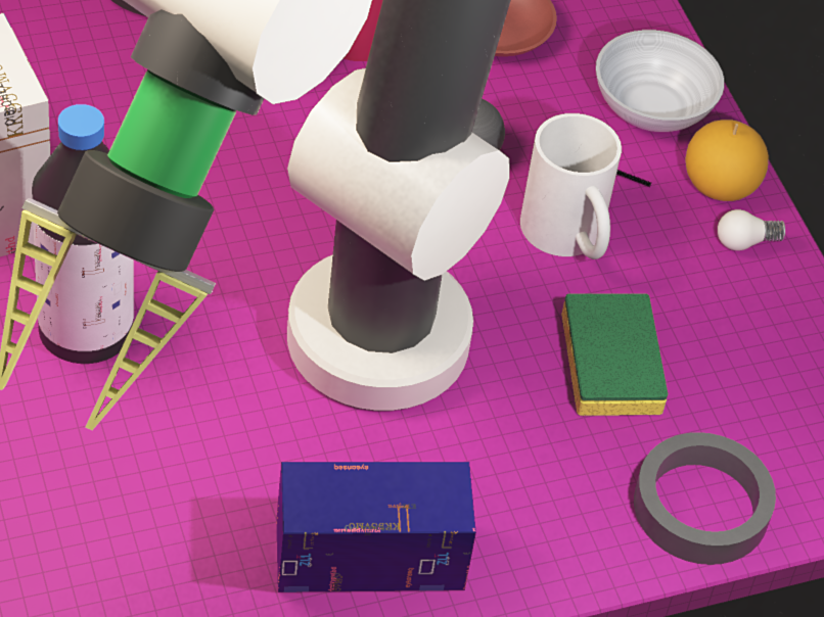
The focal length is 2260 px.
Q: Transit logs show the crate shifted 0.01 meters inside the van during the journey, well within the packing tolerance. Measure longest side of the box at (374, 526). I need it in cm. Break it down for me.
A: Distance ~ 150.1 cm
Opposite edges: (276, 527), (474, 527)
Size in pixels = 474 - 276 = 198 px
Actual size = distance * size in pixels / focal length = 150.1 * 198 / 2260 = 13.2 cm
